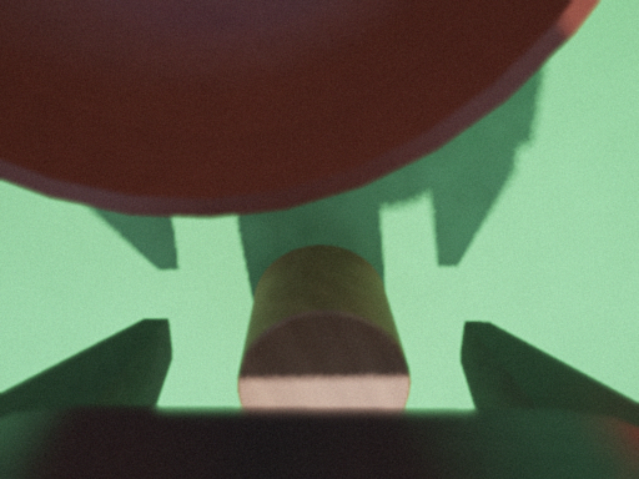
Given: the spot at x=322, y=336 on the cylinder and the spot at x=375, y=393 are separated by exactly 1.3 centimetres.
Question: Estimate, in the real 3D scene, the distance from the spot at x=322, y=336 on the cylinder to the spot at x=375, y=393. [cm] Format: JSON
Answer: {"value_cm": 1.3}

